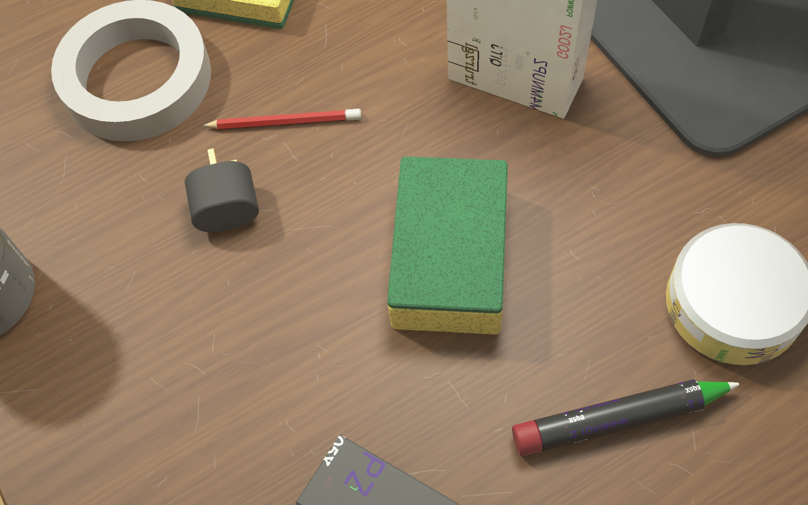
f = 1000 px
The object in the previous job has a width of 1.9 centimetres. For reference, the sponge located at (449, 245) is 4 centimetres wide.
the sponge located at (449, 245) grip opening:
4 centimetres
